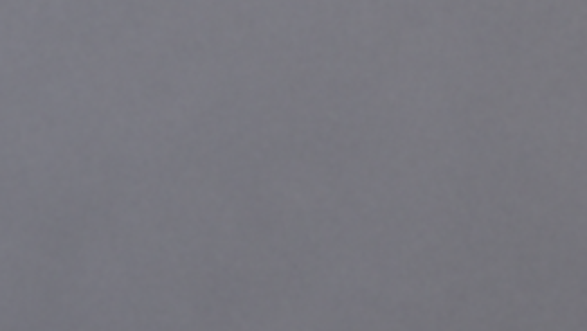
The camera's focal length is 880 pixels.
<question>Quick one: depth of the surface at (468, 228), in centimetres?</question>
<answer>27.3</answer>
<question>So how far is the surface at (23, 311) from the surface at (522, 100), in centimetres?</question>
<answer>18.5</answer>
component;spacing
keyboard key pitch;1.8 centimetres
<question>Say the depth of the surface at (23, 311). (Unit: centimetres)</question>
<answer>32</answer>
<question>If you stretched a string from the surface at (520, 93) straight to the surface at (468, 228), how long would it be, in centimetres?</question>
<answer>4.5</answer>
